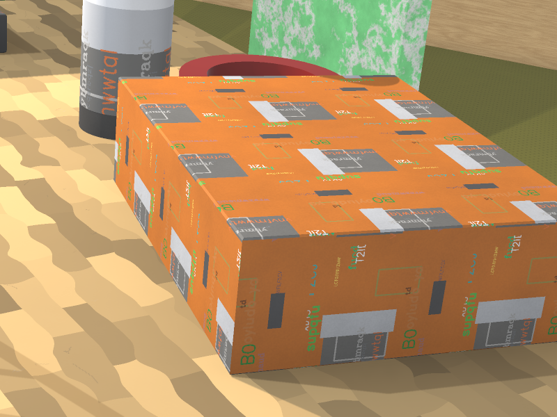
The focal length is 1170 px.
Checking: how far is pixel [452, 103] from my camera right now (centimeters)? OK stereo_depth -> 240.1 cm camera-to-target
240.1 cm
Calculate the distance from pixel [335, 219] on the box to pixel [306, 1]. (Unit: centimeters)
approximately 177.3 cm
